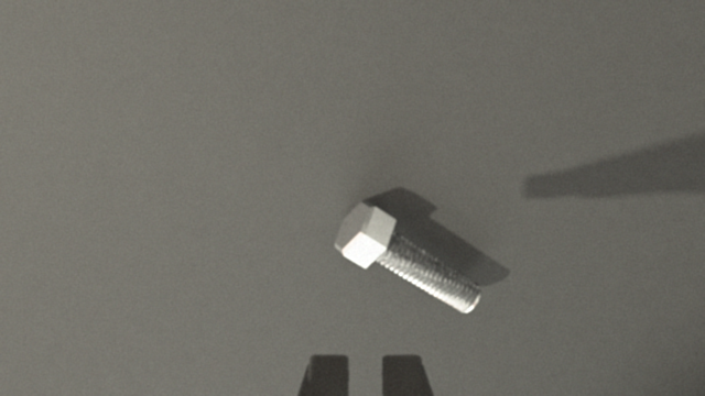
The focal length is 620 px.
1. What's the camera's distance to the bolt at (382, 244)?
16.4 cm.
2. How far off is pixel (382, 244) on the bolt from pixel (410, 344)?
6 cm.
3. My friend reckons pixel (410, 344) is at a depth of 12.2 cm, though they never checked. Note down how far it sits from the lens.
21 cm.
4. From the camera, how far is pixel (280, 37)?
14.8 cm.
